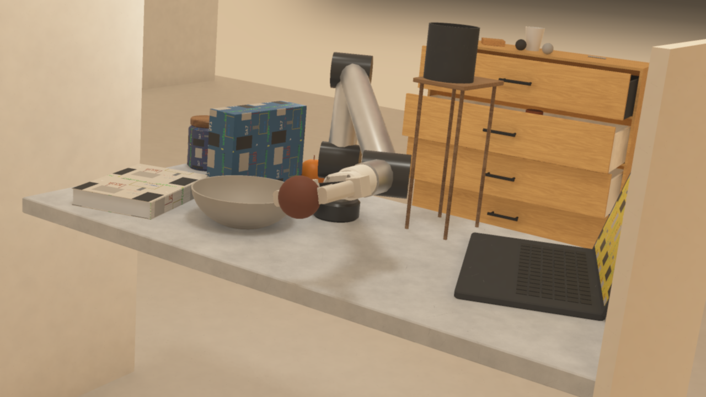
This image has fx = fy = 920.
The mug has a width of 0.087 m.
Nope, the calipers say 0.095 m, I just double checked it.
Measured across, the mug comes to 0.095 m.
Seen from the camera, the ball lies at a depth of 1.28 m.
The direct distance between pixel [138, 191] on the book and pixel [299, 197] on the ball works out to 0.631 m.
